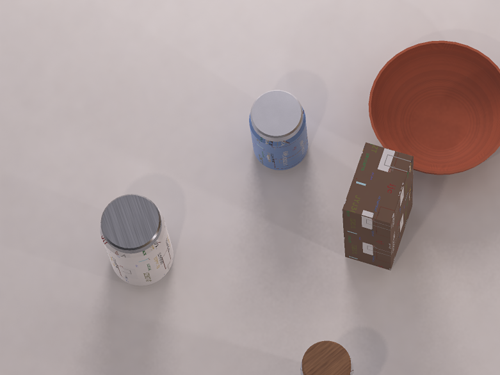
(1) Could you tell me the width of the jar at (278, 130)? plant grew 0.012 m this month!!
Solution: 0.07 m
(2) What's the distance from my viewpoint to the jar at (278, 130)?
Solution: 2.52 m
